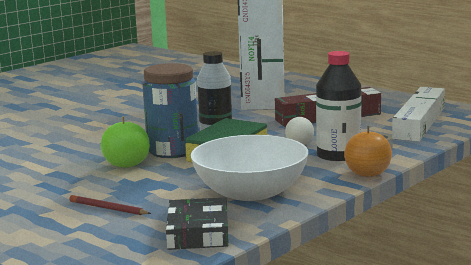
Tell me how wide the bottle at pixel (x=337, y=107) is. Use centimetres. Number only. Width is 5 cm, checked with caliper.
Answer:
5
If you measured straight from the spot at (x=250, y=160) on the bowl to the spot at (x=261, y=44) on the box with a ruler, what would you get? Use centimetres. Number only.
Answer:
27
